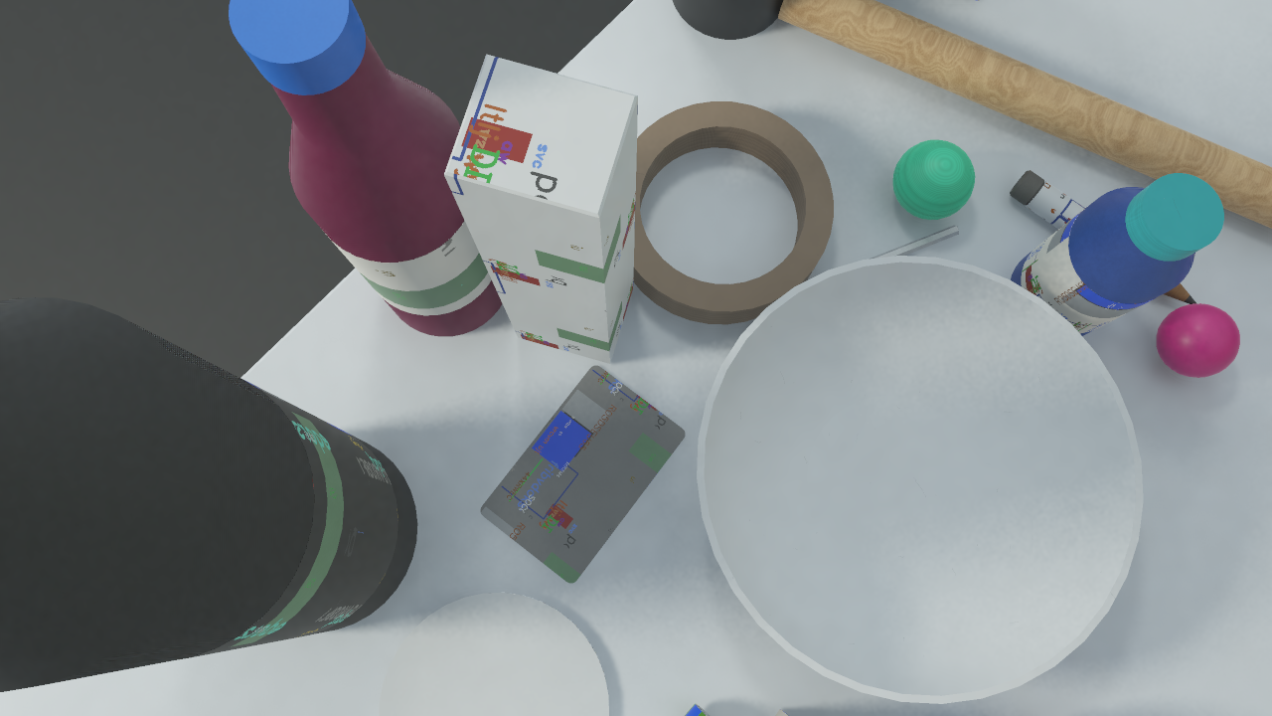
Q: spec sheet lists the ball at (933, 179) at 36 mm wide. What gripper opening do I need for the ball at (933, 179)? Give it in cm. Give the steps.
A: True span = 3.6 cm, as given
No estimate is needed, so the answer is 3.6 cm.
